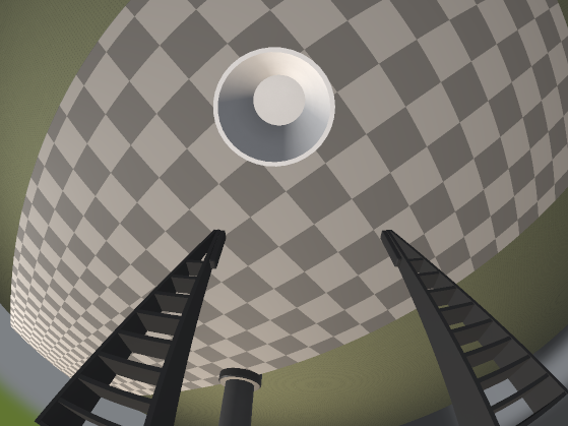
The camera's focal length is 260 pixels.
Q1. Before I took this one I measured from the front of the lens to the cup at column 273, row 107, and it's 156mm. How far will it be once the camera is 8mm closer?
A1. 148mm

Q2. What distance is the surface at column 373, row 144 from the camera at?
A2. approx. 169mm

